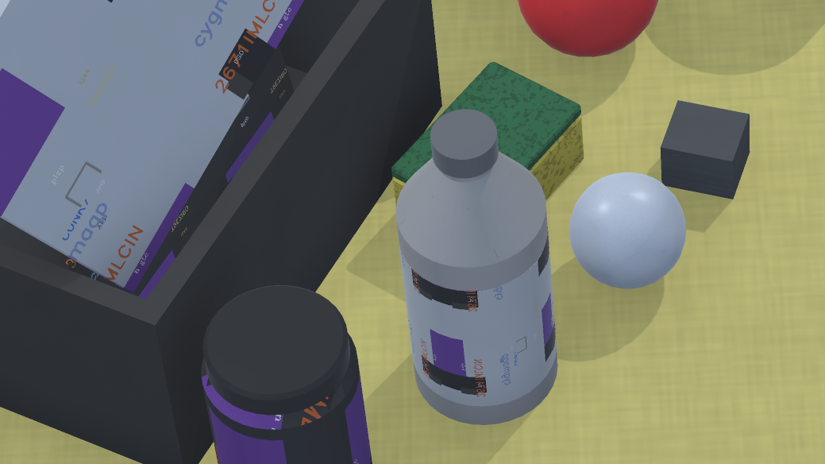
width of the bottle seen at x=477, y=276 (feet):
0.2
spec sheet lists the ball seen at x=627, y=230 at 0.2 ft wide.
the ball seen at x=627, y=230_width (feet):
0.2
